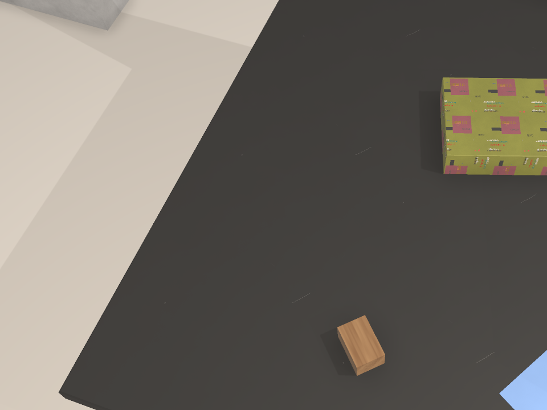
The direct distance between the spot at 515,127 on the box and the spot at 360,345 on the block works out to 38 cm.
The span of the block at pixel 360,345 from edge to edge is 4 cm.
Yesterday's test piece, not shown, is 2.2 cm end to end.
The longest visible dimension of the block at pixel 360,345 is 6.2 cm.
